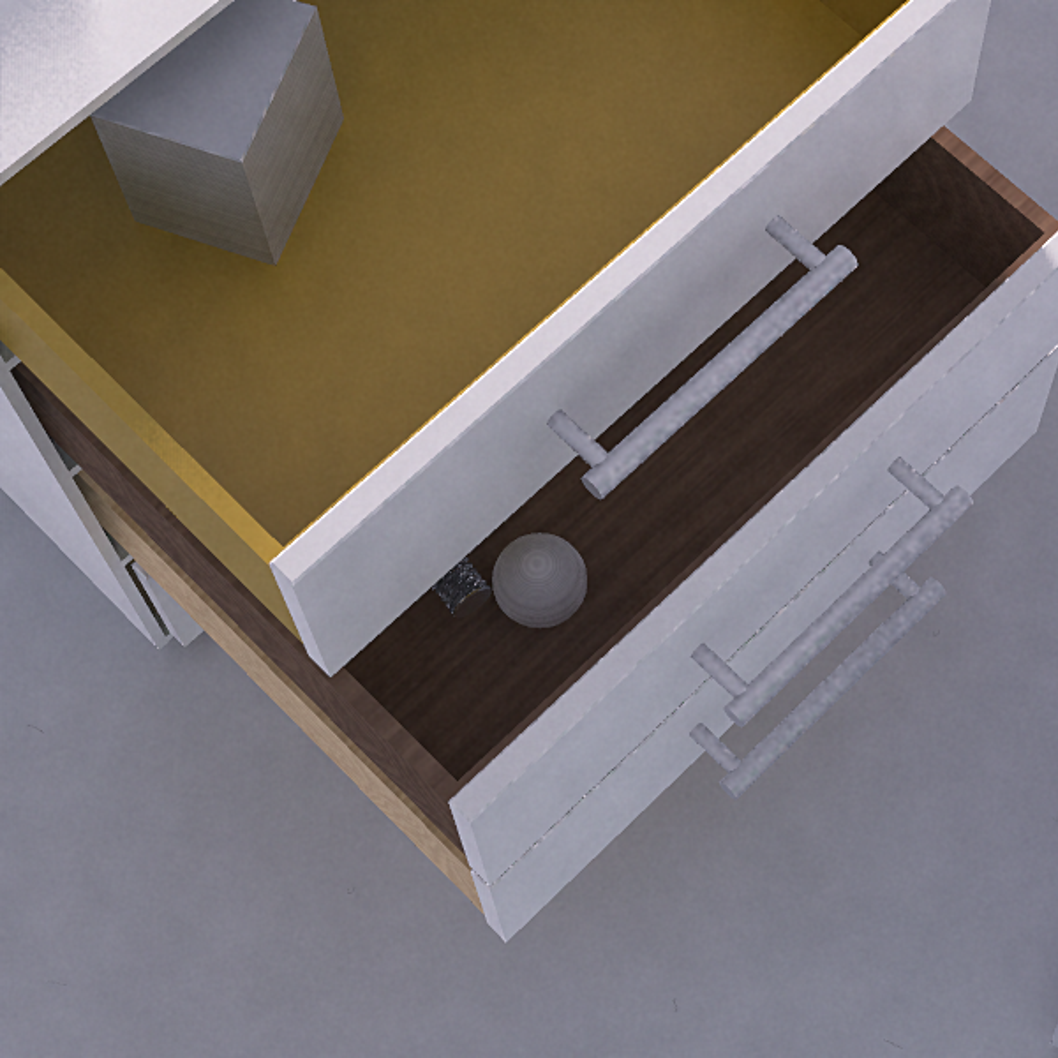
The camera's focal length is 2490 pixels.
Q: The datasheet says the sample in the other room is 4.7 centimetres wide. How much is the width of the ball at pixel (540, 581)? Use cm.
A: 3.9 cm
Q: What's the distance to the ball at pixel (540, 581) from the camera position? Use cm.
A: 102.2 cm
